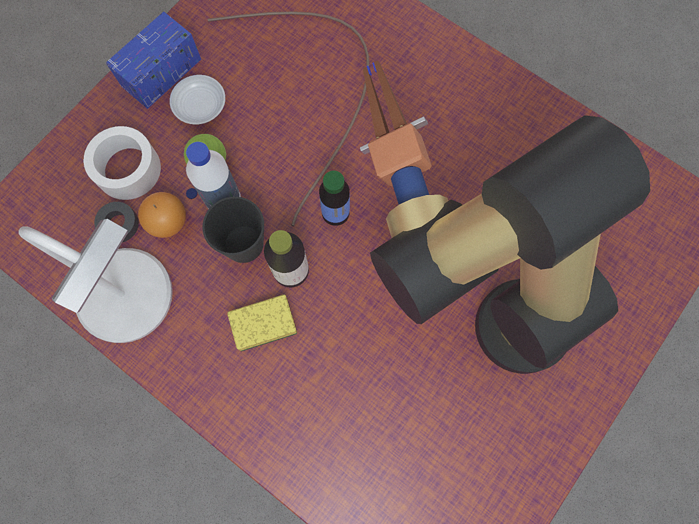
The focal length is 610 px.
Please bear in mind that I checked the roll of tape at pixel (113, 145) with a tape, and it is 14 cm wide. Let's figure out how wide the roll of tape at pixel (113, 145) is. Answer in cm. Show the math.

Physical size ≈ 14.0 cm (your figure)
So the width is 14.0 cm.
